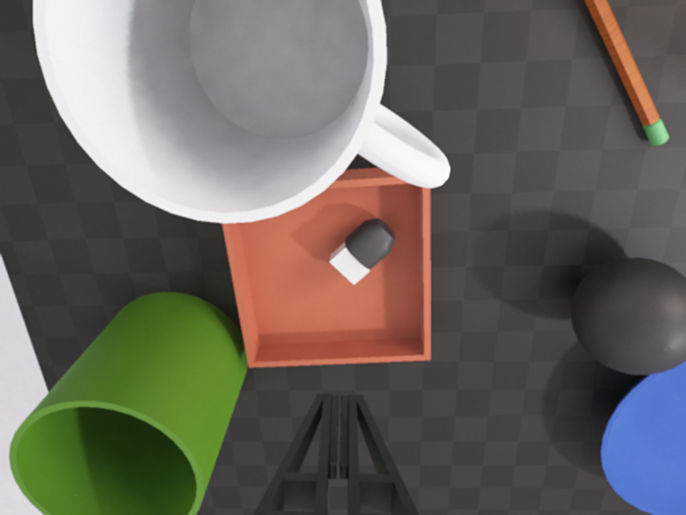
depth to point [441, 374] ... 295mm
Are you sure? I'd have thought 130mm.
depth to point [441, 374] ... 295mm
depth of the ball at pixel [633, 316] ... 218mm
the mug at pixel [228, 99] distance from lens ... 231mm
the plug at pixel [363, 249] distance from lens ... 241mm
